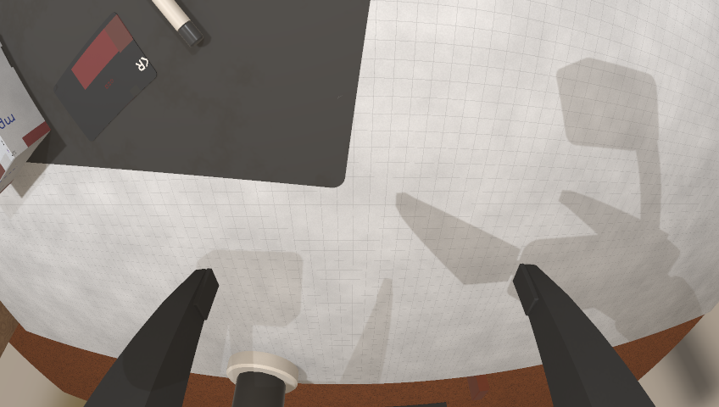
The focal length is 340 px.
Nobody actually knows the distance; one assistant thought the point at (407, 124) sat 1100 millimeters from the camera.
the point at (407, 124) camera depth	202 millimeters.
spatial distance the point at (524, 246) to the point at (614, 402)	228 millimeters.
